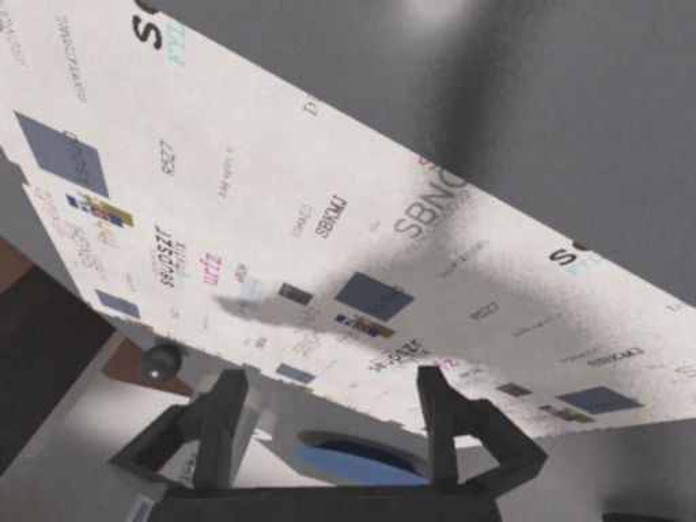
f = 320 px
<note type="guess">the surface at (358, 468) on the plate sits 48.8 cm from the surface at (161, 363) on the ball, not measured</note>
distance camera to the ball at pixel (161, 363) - 22.2 cm
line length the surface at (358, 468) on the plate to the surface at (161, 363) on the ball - 31.1 cm
